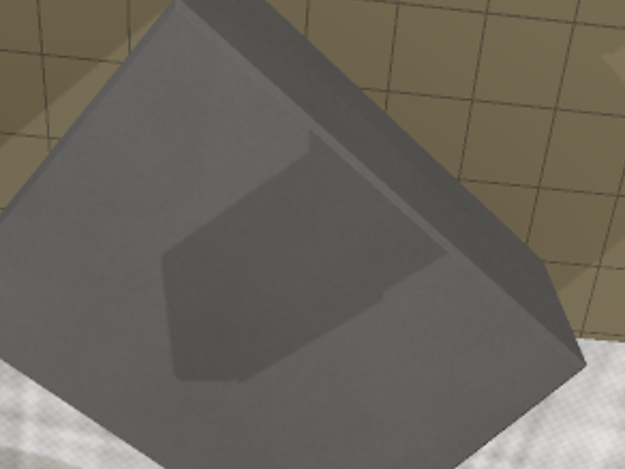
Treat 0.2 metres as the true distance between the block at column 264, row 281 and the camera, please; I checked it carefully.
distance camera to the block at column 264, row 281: 0.2 metres
